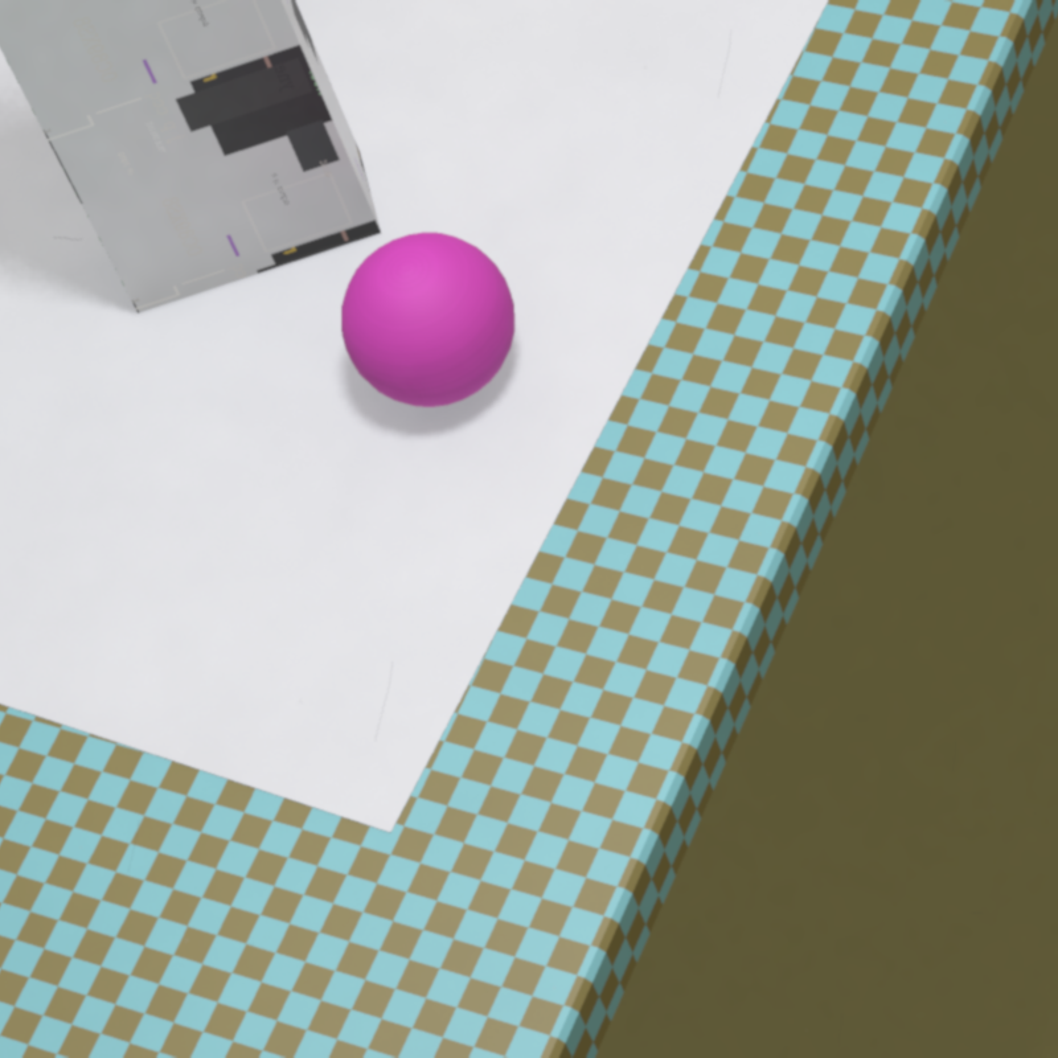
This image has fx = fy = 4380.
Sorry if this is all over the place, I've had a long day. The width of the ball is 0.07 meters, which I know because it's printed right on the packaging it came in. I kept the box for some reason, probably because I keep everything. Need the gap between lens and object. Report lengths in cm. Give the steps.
Real size = 7.0 cm (your figure)
Opposite edges: (341, 319), (513, 319)
Apparent size = 513 - 341 = 172 px
Depth = focal length · real size / apparent size = 4380 · 7.0 / 172 = 178.3 cm
